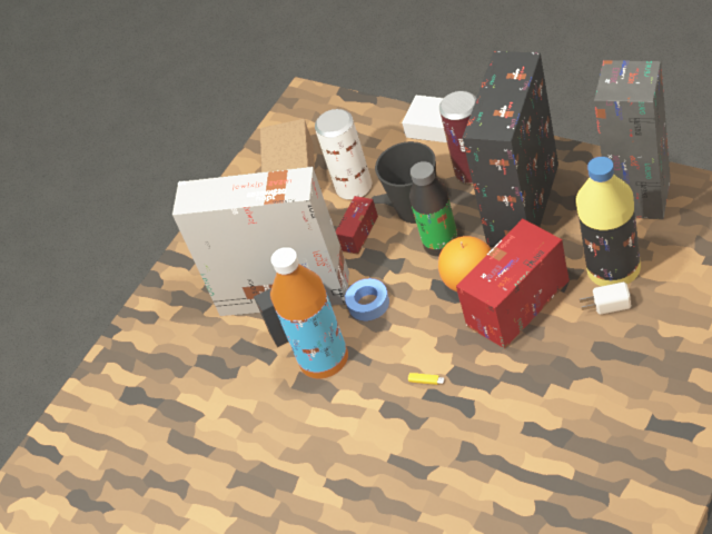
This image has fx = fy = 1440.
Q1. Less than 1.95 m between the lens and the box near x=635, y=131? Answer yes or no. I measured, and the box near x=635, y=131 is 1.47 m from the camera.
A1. yes

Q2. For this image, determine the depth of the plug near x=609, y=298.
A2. around 1.48 m

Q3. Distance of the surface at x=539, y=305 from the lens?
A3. around 1.51 m

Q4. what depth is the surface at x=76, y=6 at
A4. around 3 m

